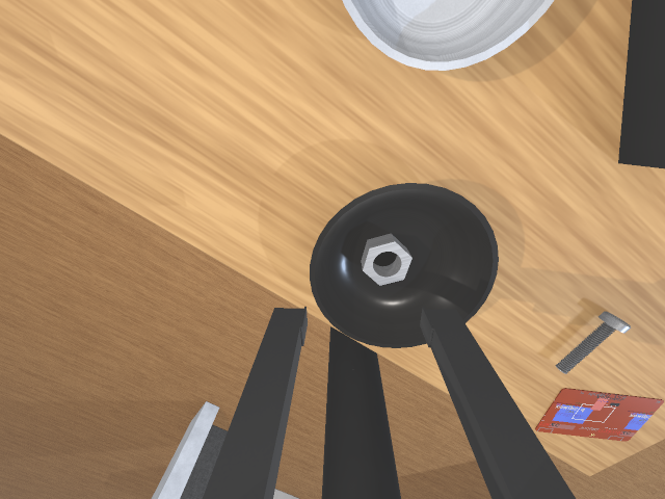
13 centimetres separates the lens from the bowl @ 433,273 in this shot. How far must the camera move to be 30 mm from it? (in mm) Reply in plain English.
That comes to 100 mm.
